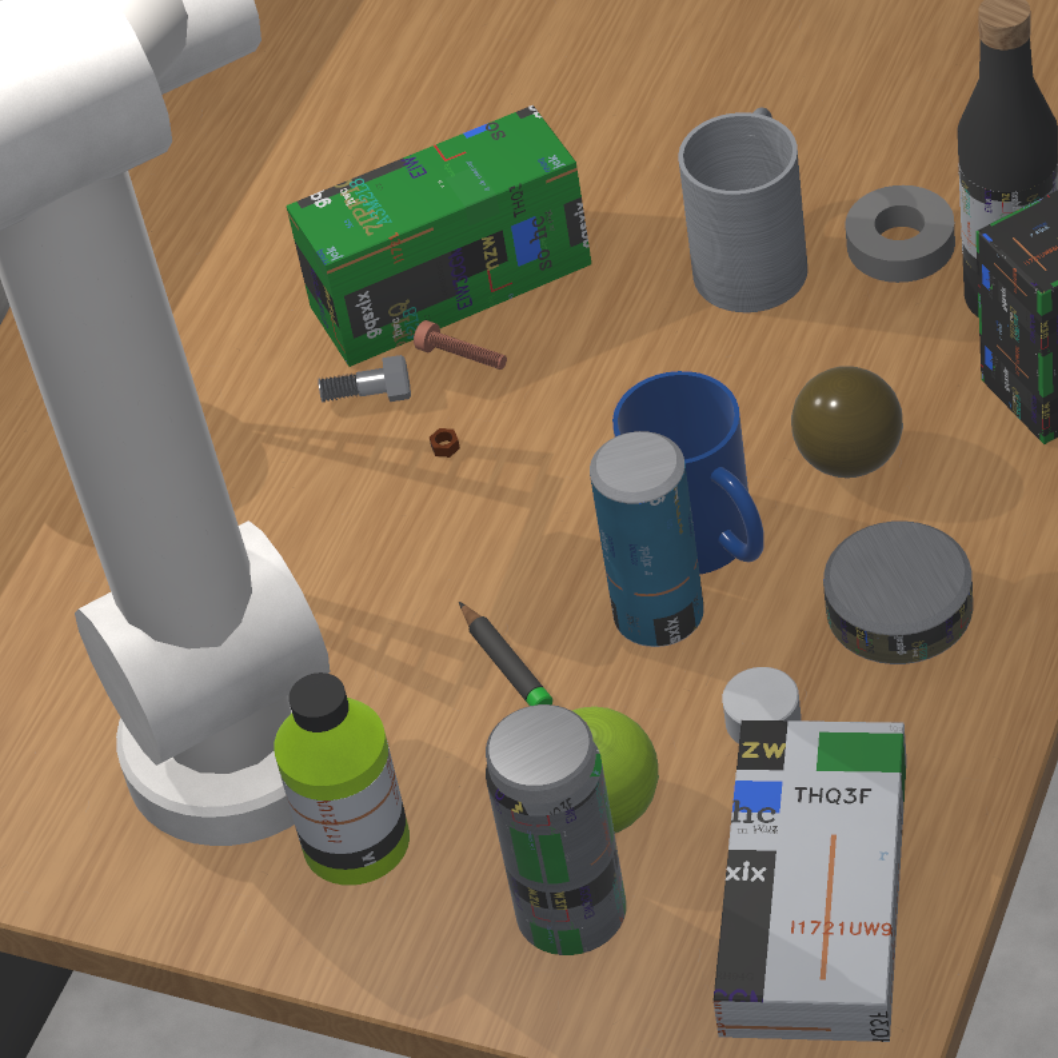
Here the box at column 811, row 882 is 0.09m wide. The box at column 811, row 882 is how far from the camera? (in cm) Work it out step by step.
Real size ≈ 9.0 cm (as stated)
Opposite edges: (726, 875), (898, 885)
Apparent size = sqrt((898 - 726)^2 + (885 - 875)^2) = 172 px
Focal length ≈ 3460 px
Depth = focal length * real size / apparent size = 3460 * 9.0 / 172 = 181.0 cm
